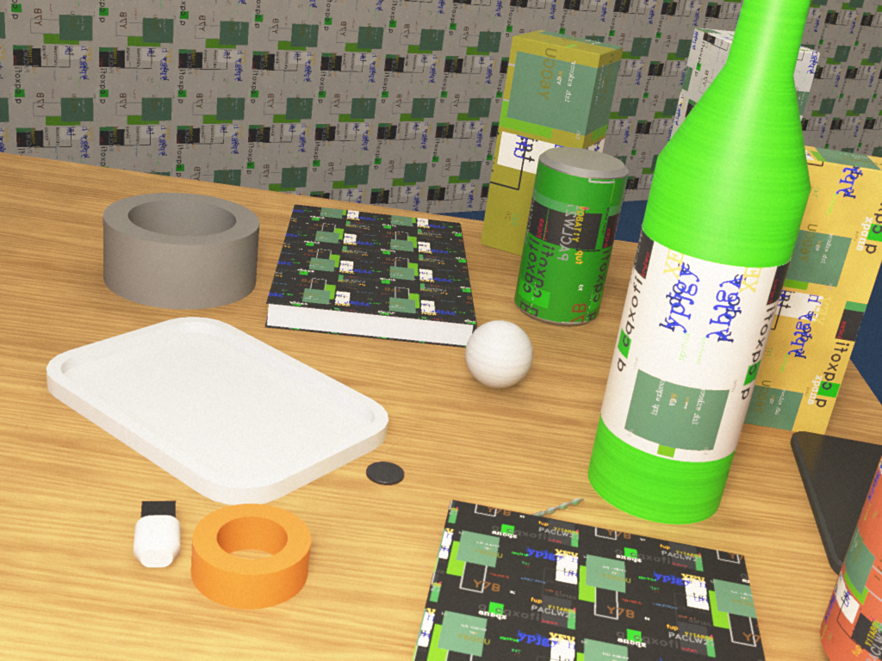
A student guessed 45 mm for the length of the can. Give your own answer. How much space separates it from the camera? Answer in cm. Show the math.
Real size ≈ 13.2 cm
Opposite edges: (551, 324), (586, 149)
Size in pixels = √((586 − 551)² + (324 − 149)²) = 178 px
Focal length ≈ 1050 px
Distance = focal length × real size / size in pixels = 1050 × 13.2 / 178 = 77.9 cm
